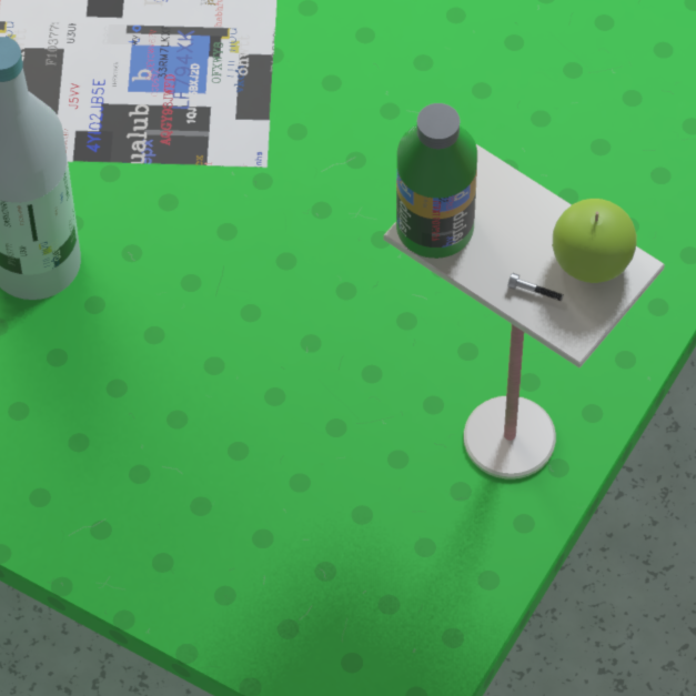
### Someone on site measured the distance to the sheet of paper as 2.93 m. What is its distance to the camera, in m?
2.93 m from the camera.

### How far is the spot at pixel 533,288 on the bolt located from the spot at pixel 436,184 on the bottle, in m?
Straight line: 0.12 m.

